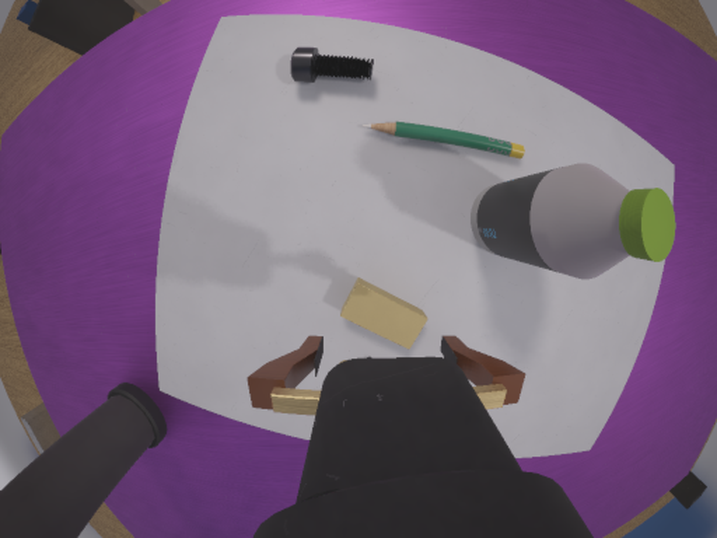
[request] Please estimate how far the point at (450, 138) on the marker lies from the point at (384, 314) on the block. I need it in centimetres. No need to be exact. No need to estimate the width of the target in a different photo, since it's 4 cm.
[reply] 15 cm
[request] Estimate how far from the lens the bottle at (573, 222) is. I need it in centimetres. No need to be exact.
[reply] 11 cm
